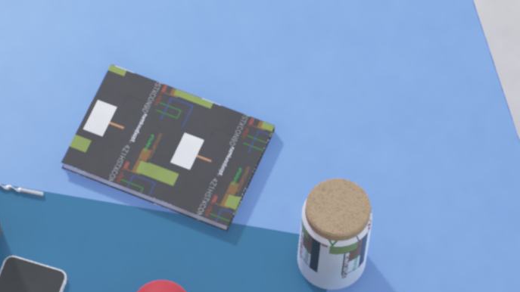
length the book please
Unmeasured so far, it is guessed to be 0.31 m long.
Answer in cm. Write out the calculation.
Distance ≈ 287.2 cm
Opposite edges: (86, 115), (252, 178)
Apparent size = √((252 - 86)² + (178 - 115)²) = 178 px
Focal length ≈ 2570 px
Actual size = distance × apparent size / focal length = 287.2 × 178 / 2570 = 19.9 cm
